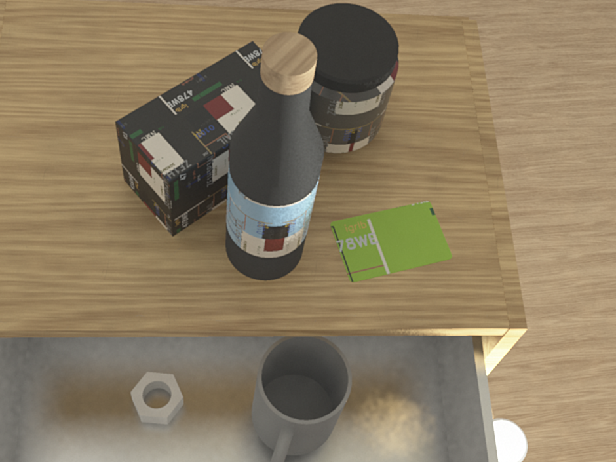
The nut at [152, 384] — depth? Around 76.8 cm.
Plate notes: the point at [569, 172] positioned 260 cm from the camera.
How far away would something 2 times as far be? That would be 520 cm.
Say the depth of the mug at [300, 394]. It's 79.1 cm away.
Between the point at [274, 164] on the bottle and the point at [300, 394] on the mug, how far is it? Straight line: 31.2 cm.
